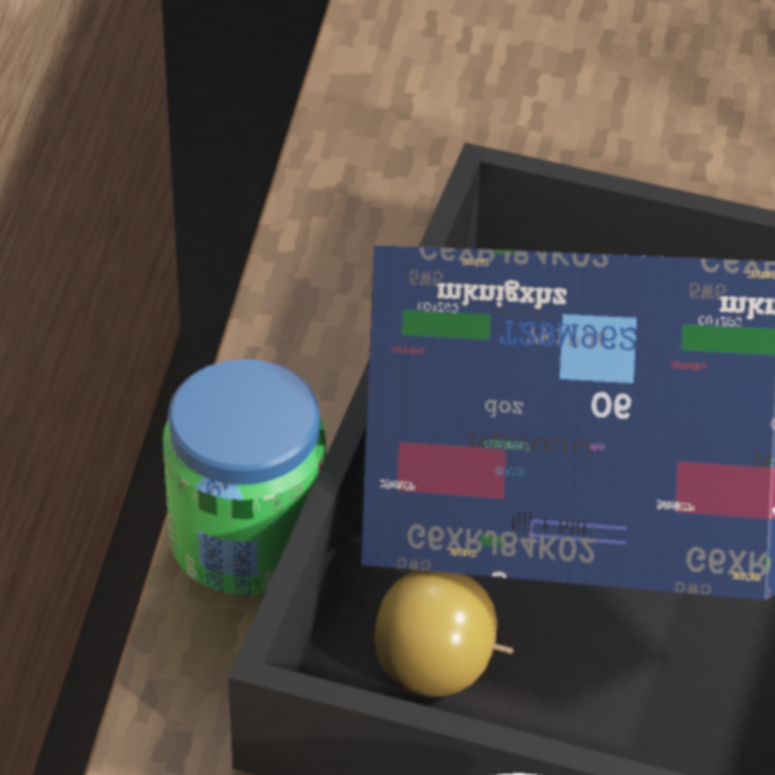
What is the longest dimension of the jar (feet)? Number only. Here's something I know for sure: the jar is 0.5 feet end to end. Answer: 0.5
